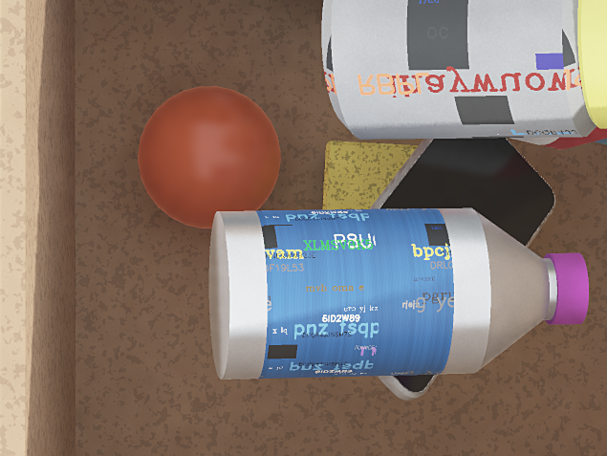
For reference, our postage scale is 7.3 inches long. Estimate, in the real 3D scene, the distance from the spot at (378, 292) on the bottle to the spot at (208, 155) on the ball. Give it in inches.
about 6.3 inches
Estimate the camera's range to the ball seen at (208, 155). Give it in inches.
about 42.3 inches
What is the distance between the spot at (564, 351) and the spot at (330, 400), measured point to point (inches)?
about 4.5 inches
